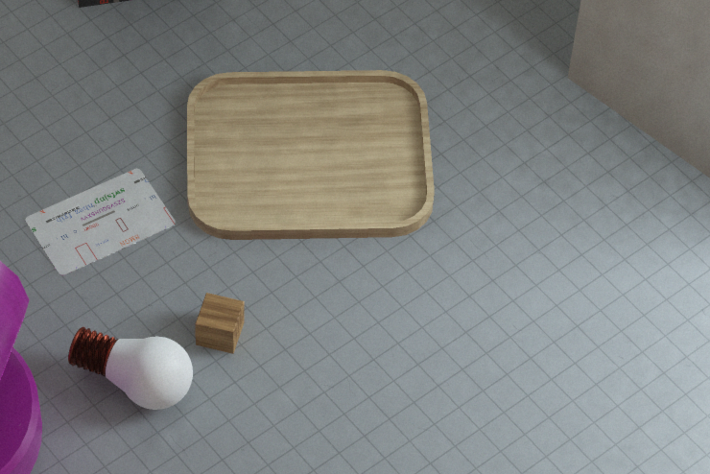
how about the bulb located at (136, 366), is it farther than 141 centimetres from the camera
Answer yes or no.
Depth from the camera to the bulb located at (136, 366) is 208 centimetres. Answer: Yes.
